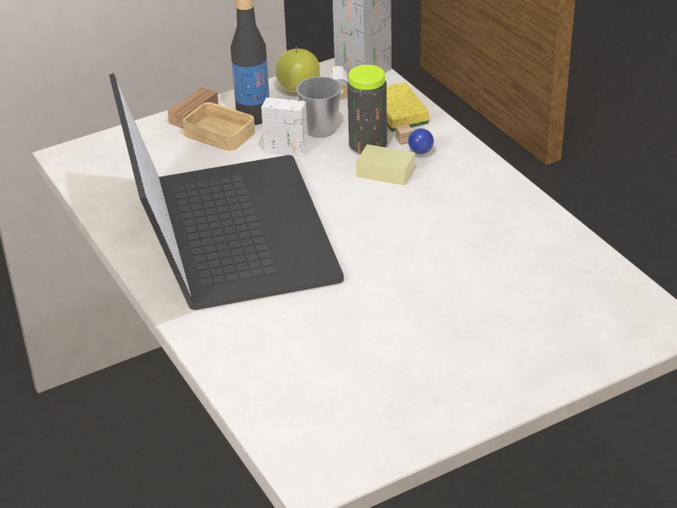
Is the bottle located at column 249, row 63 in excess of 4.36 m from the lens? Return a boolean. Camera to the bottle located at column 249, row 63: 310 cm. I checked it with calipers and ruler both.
False.
